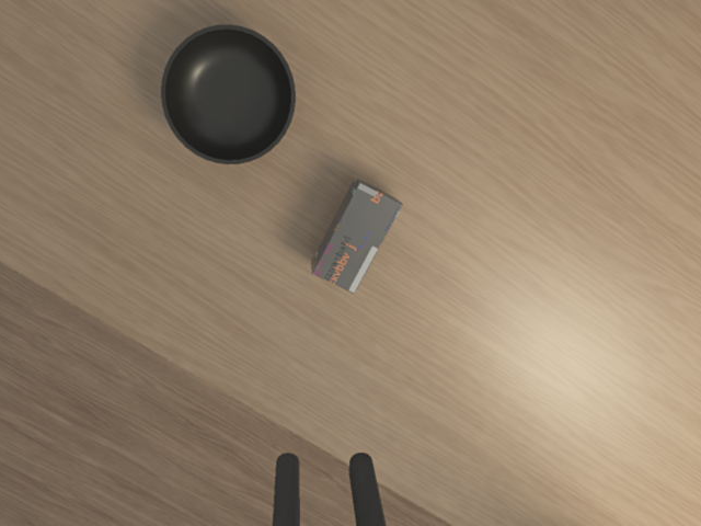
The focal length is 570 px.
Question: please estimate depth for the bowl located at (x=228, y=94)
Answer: 16.2 in

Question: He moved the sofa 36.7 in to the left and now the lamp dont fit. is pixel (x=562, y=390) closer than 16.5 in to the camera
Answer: No

